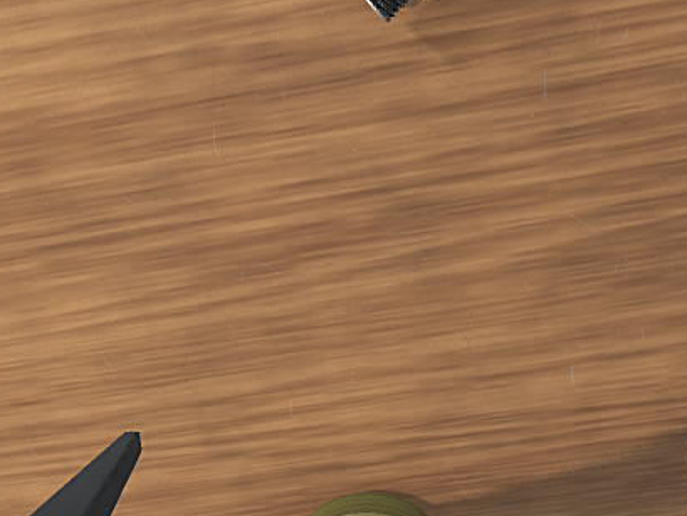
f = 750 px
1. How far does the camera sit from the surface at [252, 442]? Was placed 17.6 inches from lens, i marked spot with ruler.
17.6 inches
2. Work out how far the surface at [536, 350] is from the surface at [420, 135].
5.4 inches
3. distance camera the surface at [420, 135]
14.2 inches
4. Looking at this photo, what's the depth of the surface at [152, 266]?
15.8 inches
